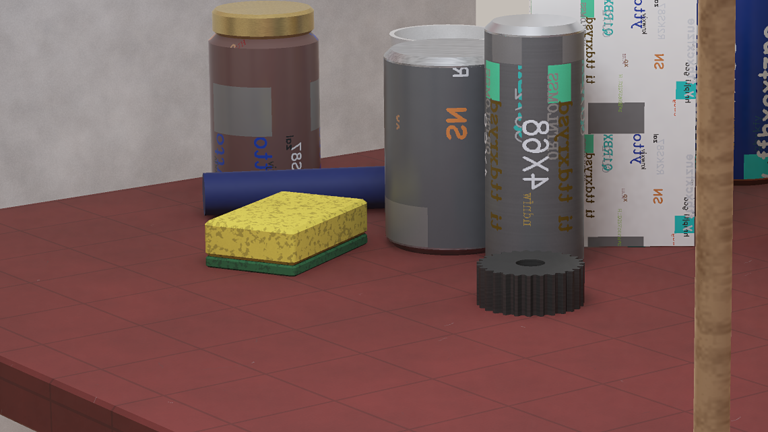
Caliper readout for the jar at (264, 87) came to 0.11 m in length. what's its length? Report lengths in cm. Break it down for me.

Real size ≈ 11.0 cm, as given
So the length is 11.0 cm.
